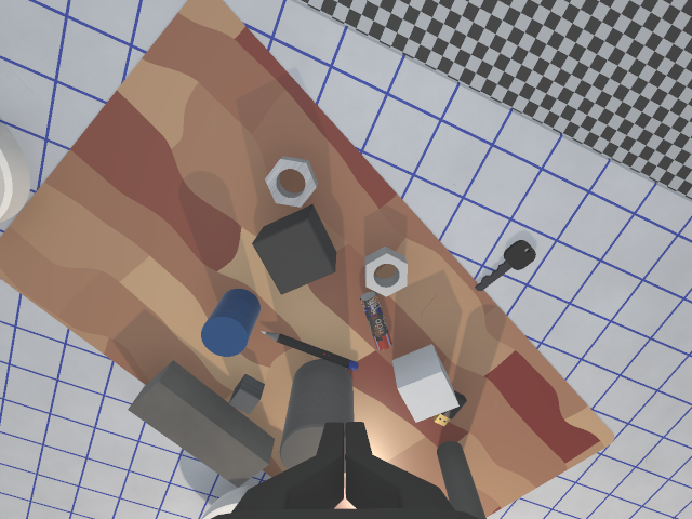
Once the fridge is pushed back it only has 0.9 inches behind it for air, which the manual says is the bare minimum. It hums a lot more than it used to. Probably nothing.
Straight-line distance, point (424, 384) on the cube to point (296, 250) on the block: 6 inches.
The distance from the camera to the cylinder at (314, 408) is 11.9 inches.
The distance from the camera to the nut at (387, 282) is 12.8 inches.
